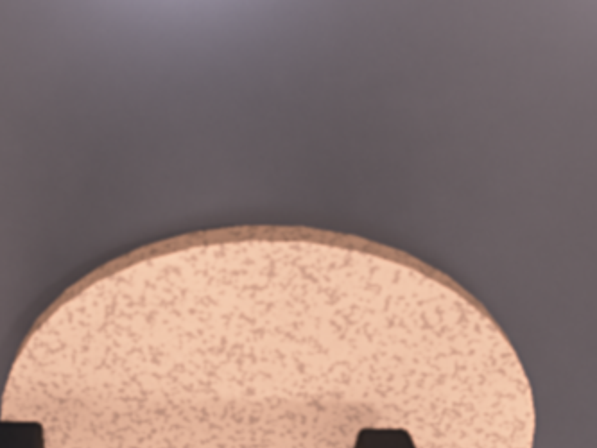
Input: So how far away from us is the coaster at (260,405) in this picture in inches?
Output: Maybe 4.7 inches.
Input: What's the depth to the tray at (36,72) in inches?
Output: Estimated at 3.6 inches.
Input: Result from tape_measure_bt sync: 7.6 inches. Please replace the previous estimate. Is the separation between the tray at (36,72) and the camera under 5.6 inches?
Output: No
